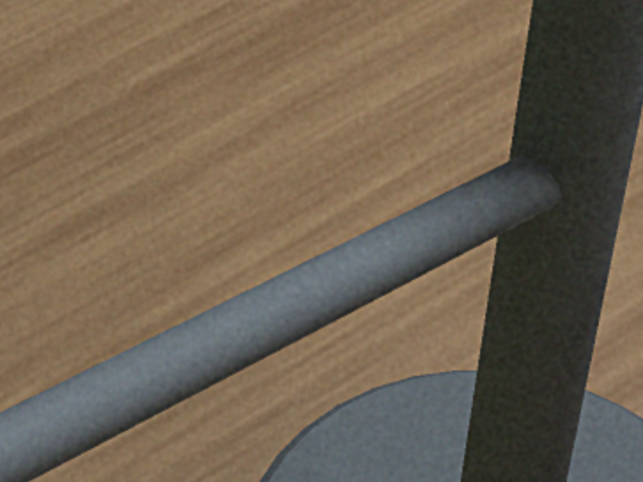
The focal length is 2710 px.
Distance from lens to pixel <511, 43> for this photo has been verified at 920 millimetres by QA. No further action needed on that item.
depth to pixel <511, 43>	920 millimetres.
